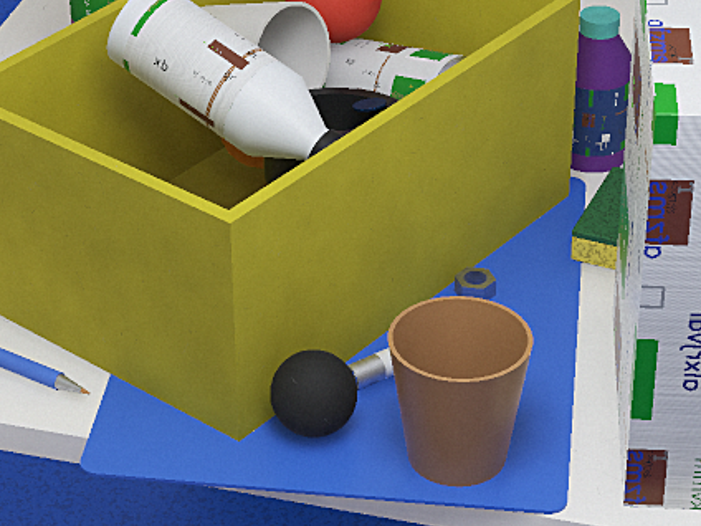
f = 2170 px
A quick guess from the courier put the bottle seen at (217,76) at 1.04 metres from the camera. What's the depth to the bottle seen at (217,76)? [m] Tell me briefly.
It's roughly 1.45 metres from the lens.
